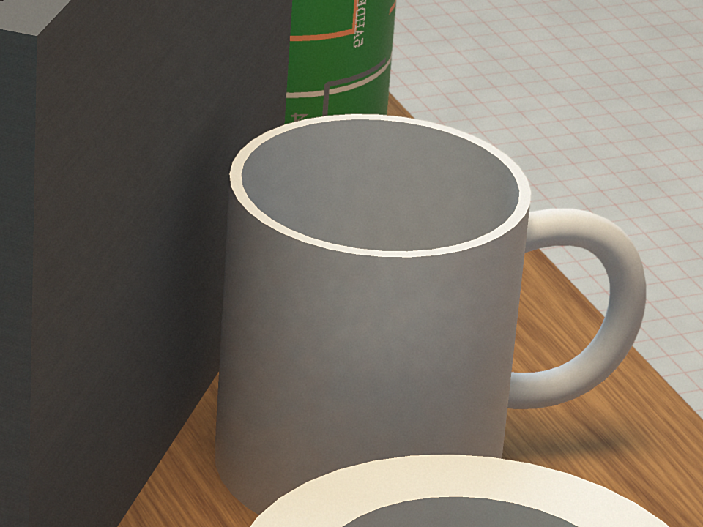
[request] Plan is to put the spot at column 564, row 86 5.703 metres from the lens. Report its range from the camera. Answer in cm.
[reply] 277.7
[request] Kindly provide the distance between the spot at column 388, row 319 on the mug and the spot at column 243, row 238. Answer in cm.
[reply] 4.4
